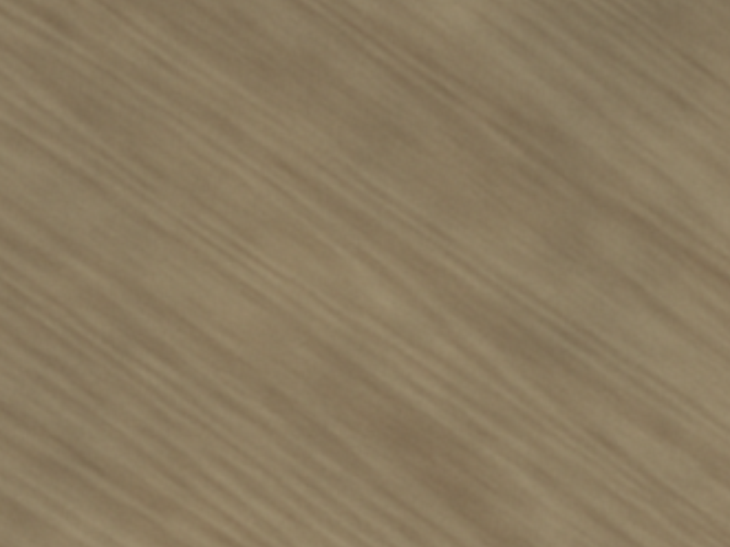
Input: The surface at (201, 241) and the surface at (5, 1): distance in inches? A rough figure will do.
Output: 2 inches
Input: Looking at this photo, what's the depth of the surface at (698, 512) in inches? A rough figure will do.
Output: 10 inches
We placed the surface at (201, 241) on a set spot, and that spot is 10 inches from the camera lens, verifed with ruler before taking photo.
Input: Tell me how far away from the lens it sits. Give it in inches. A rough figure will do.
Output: 10 inches
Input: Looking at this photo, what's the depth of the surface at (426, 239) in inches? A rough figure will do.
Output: 10 inches
